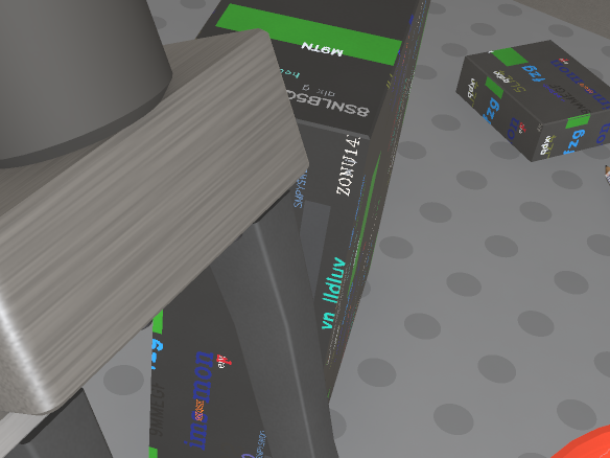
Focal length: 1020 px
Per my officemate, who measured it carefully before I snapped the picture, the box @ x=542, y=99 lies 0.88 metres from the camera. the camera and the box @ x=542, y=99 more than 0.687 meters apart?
Yes.

